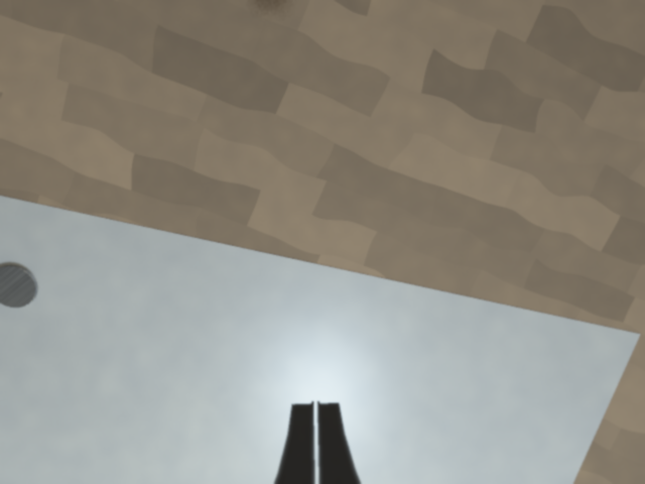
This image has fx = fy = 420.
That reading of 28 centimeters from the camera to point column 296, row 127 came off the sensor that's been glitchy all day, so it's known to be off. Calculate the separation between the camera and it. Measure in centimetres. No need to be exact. about 20 centimeters
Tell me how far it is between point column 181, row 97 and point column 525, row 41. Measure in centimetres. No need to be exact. about 16 centimeters
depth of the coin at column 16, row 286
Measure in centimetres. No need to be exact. about 21 centimeters
